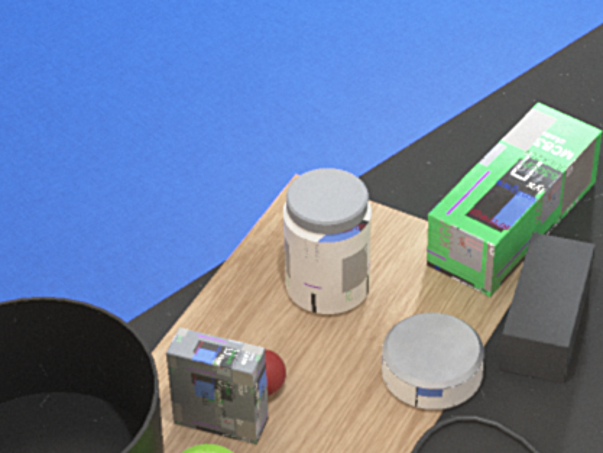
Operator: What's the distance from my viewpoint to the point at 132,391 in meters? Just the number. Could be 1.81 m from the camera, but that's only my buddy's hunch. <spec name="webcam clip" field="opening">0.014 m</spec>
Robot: 1.46
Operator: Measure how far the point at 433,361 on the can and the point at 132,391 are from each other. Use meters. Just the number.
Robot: 0.25
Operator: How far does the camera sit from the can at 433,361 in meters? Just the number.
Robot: 1.48
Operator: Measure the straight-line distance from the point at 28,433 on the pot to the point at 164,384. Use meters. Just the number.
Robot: 0.12
